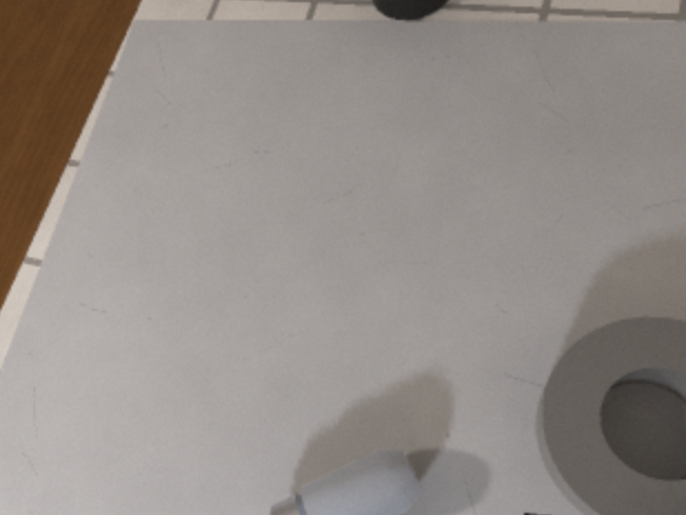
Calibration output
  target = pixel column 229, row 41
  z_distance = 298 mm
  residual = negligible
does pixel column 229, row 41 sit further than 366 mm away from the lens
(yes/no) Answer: No.
